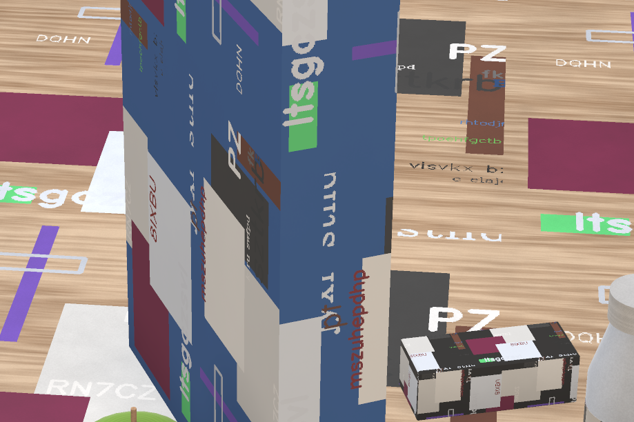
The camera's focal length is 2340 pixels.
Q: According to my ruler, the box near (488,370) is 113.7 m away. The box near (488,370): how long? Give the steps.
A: 113.7 m can't be right, so I'll go by the picture.
Distance from the camera ~ 113.7 cm
Edge pixels: (400, 380), (578, 360)
Size in the image = sqrt((578 - 400)**2 + (380 - 360)**2) = 179 px
Physical size = distance from the camera * size in the image / focal length = 113.7 * 179 / 2340 = 8.7 cm
